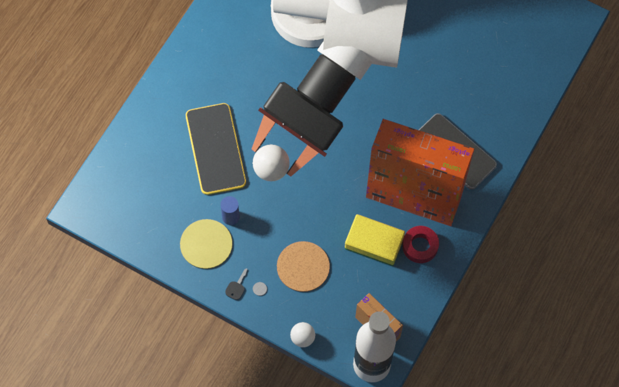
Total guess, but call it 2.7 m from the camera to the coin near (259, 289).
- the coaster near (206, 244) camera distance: 2.47 m
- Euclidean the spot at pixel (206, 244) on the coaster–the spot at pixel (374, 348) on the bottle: 0.38 m
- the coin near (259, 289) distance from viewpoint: 2.44 m
